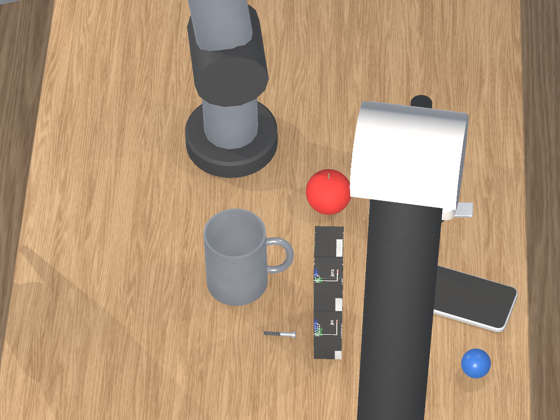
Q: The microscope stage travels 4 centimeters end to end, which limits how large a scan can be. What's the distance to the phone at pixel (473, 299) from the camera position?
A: roughly 307 centimeters
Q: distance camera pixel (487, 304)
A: roughly 307 centimeters
